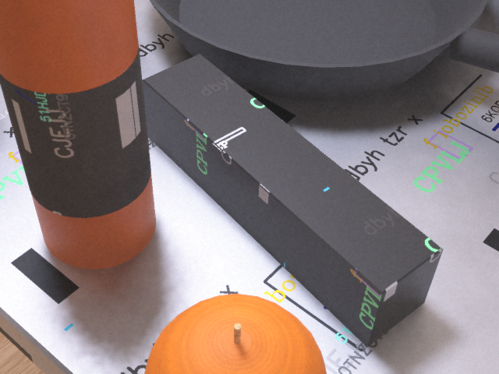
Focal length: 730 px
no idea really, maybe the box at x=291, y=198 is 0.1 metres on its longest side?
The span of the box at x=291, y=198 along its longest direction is 0.19 metres.
